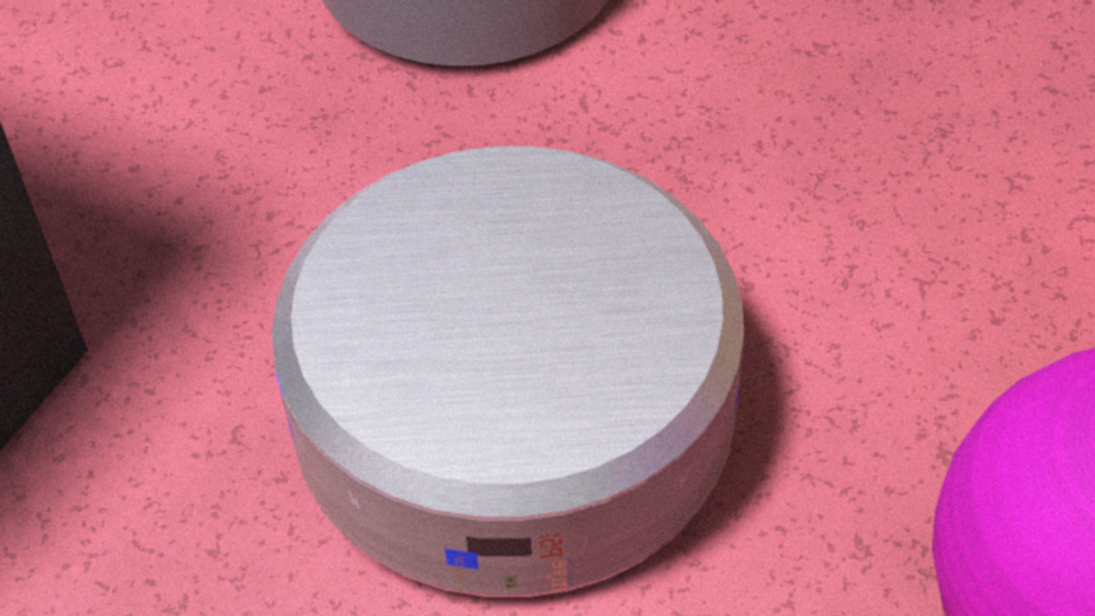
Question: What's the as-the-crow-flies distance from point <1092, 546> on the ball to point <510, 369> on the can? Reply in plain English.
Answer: About 4.1 inches apart.

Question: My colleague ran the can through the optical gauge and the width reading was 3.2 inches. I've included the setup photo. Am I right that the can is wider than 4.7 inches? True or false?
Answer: False

